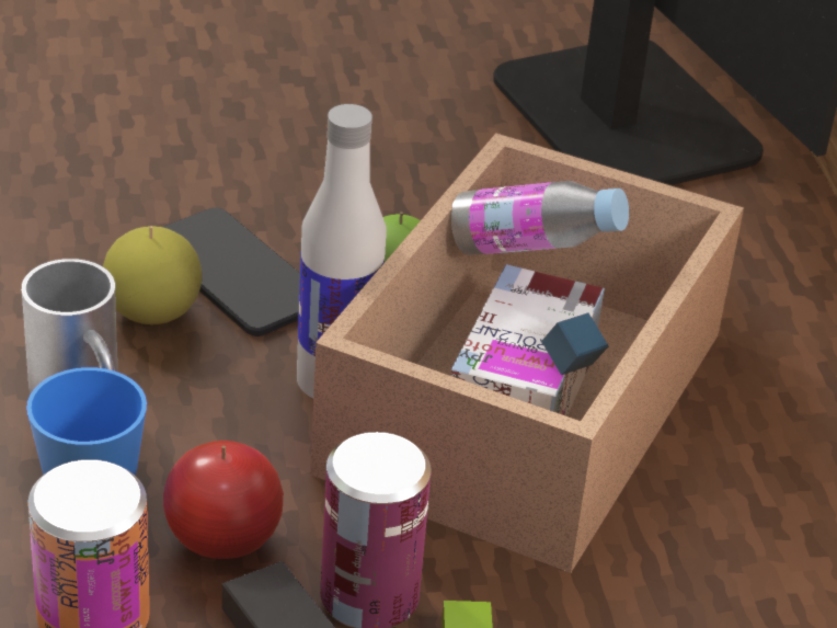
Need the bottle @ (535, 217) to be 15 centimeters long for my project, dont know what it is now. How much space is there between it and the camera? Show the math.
True span ≈ 13.0 cm
Endpoints: (451, 224), (628, 208)
Apparent span = √((628 − 451)² + (224 − 208)²) = 178 px
Focal length ≈ 2080 px
Distance = focal length × true span / apparent span = 2080 × 13.0 / 178 = 151.9 cm
